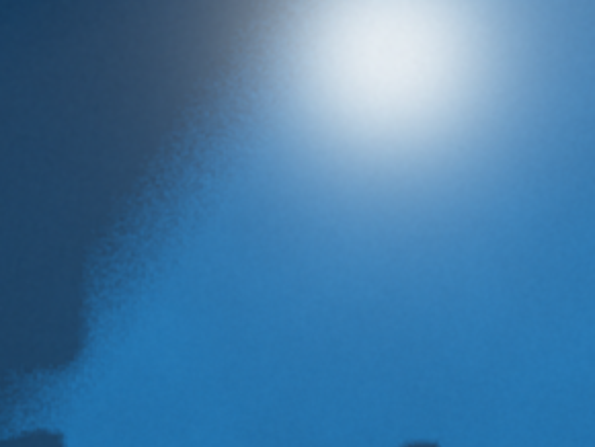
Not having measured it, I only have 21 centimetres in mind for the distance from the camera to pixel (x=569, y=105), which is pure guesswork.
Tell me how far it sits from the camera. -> 18.2 centimetres
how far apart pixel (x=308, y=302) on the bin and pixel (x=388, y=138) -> 3.6 centimetres
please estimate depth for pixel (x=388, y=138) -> 18.7 centimetres
